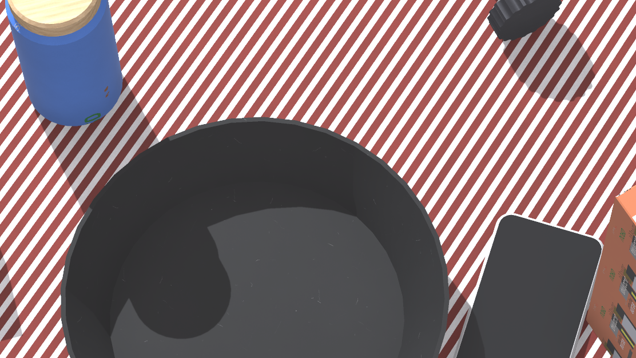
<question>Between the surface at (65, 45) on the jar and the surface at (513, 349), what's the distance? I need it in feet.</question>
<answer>About 1.1 feet.</answer>
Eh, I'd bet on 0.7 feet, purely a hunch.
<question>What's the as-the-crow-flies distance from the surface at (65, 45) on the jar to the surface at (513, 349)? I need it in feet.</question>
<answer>About 1.1 feet.</answer>
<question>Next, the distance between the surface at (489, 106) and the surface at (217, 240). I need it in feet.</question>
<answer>About 0.7 feet.</answer>
